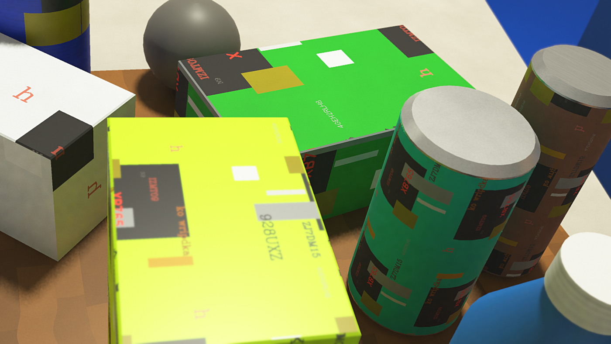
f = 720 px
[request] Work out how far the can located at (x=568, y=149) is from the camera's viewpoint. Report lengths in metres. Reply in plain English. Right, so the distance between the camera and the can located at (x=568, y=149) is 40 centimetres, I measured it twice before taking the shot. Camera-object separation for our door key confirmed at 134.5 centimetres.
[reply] The answer is 0.4 m.
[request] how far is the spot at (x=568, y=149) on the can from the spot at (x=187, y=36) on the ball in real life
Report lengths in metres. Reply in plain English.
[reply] 0.271 m
